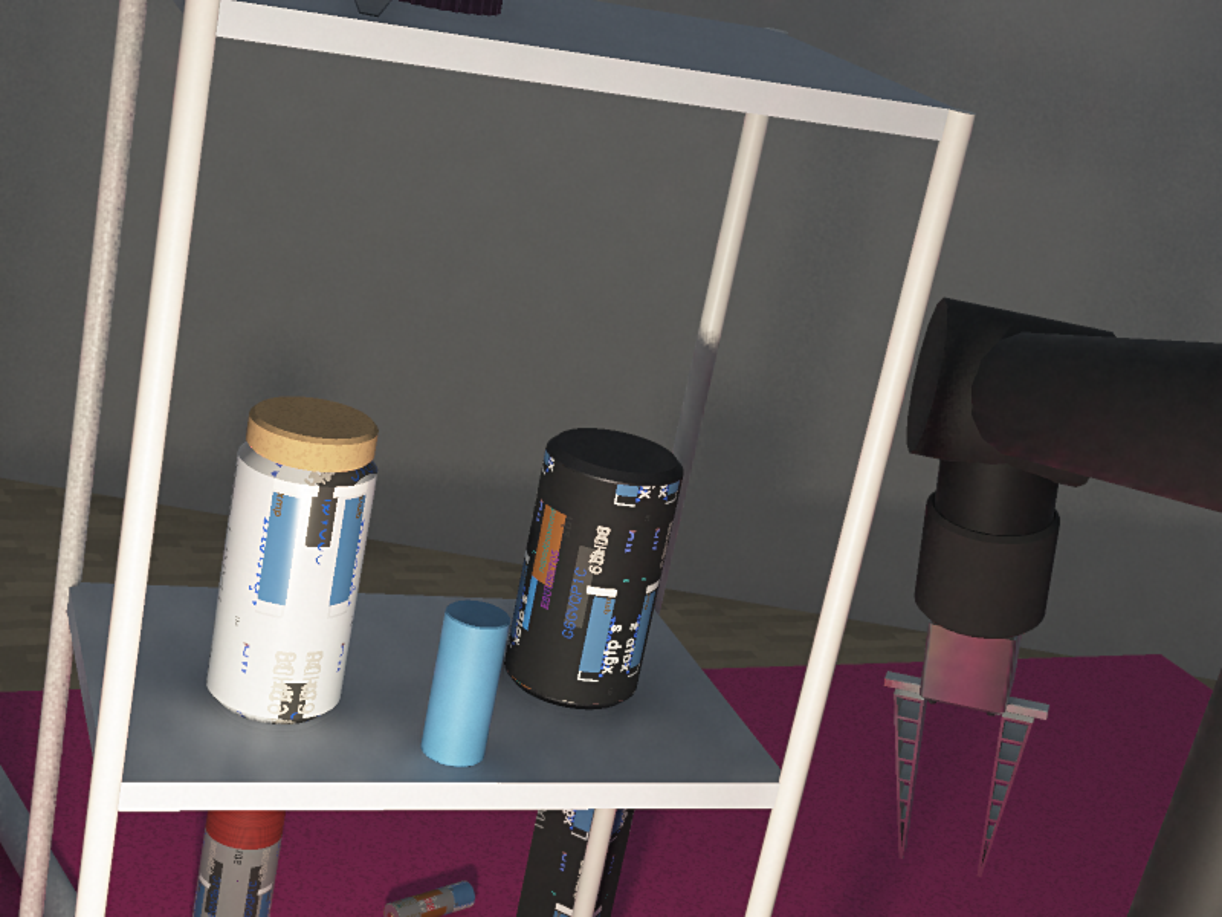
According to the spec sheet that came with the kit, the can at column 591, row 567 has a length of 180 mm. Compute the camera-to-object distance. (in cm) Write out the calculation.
Real size ≈ 18.0 cm (your figure)
Opposite edges: (565, 707), (620, 431)
Size in pixels = √((620 - 565)² + (707 - 431)²) = 281 px
Focal length ≈ 1930 px
Depth = focal length × real size / size in pixels = 1930 × 18.0 / 281 = 123.6 cm
